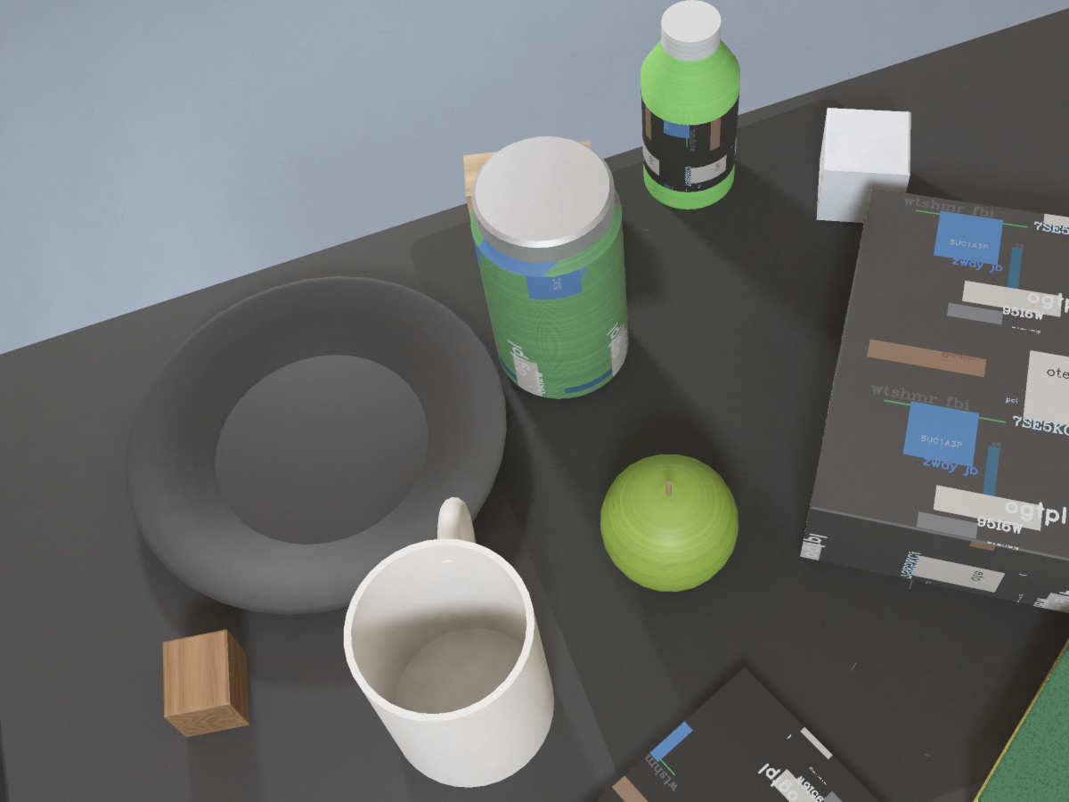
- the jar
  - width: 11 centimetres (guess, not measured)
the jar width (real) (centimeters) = 7
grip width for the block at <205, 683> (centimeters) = 4
